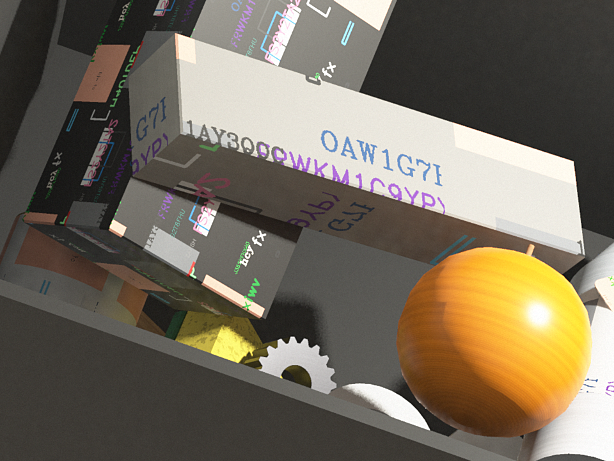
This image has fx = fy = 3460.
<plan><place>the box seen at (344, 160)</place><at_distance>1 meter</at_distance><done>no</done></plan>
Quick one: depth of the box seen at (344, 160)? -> About 1.4 meters.
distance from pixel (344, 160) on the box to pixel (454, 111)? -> About 0.22 meters.
